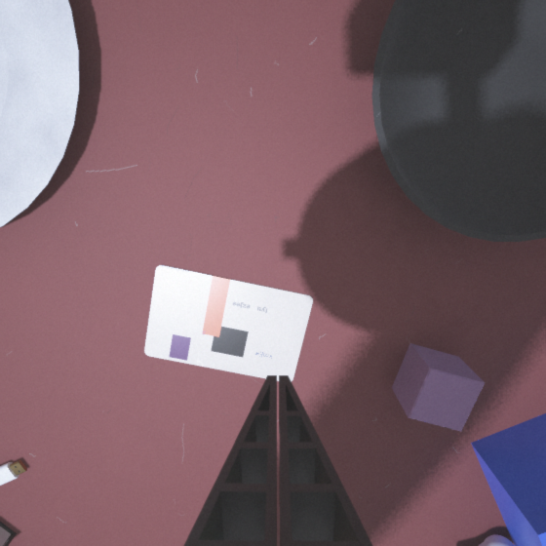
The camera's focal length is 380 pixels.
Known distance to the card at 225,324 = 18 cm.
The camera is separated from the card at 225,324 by 18 cm.
